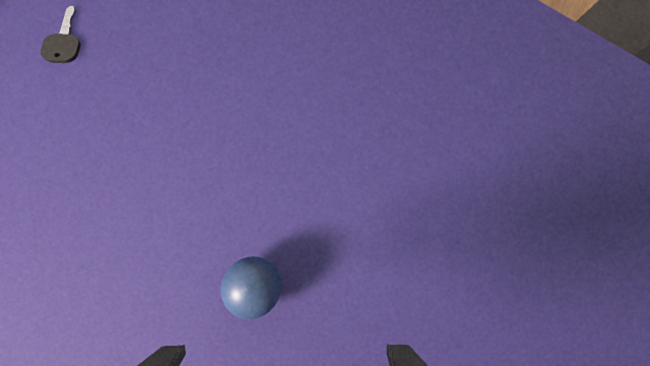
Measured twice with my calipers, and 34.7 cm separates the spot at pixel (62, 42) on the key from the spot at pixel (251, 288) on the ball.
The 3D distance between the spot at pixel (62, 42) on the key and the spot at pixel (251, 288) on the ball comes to 34.7 cm.
